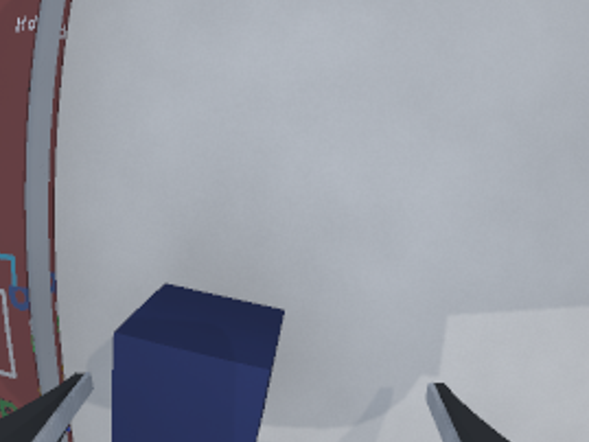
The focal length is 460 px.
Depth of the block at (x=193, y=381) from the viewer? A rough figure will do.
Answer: 9 cm
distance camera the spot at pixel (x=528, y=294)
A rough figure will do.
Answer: 11 cm
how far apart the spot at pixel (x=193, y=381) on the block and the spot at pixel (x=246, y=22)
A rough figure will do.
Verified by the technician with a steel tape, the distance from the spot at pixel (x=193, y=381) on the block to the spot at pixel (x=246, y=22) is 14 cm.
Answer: 14 cm
